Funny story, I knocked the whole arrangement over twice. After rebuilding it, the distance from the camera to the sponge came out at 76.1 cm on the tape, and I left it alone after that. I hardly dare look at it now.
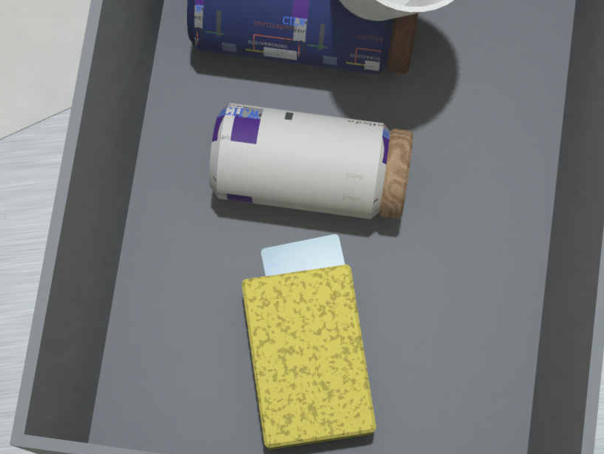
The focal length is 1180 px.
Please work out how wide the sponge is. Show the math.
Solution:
Depth ≈ 76.1 cm (your figure)
Endpoints: (253, 365), (363, 349)
Span in pixels = √((363 − 253)² + (365 − 349)²) = 111 px
True span = depth × span in pixels / focal length = 76.1 × 111 / 1180 = 7.2 cm
